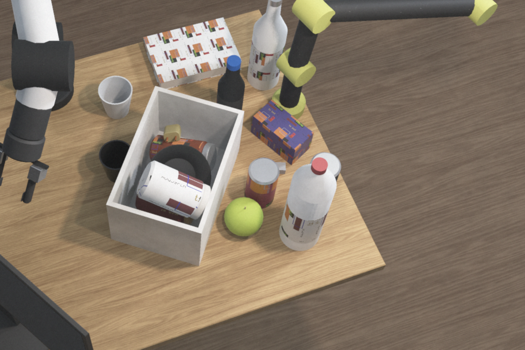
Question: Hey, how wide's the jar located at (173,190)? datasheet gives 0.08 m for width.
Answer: 0.08 m.

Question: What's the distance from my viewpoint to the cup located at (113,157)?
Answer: 2.03 m.

